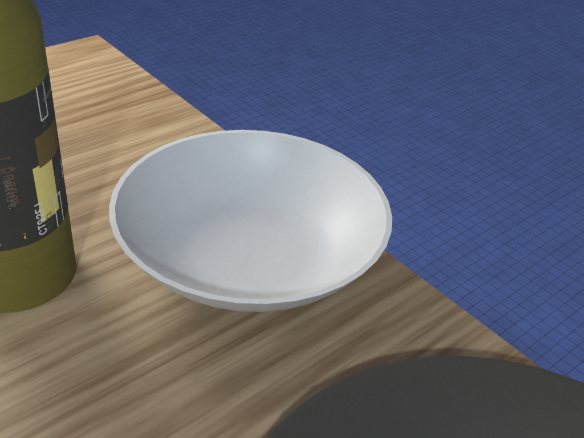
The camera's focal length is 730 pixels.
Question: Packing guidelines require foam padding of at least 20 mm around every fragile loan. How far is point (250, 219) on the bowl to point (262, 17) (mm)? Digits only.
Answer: 2328

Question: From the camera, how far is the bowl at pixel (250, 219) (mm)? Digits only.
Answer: 423

